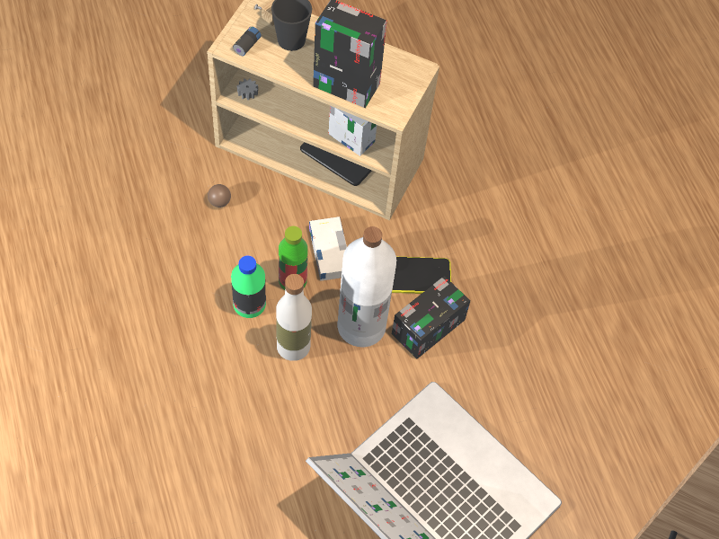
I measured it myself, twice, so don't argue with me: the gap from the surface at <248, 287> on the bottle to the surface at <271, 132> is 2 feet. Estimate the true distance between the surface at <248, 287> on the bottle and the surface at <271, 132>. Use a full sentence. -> A string stretched from the surface at <248, 287> on the bottle to the surface at <271, 132> would measure 2 feet.
